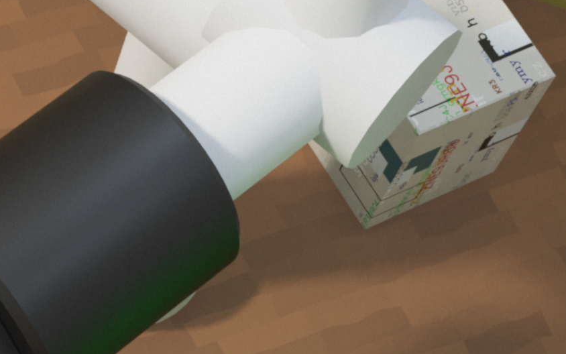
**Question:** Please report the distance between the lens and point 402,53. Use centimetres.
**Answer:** 69.5

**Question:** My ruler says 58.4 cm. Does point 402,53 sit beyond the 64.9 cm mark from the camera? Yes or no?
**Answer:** No

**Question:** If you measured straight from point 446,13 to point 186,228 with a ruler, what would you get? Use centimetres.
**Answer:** 22.4

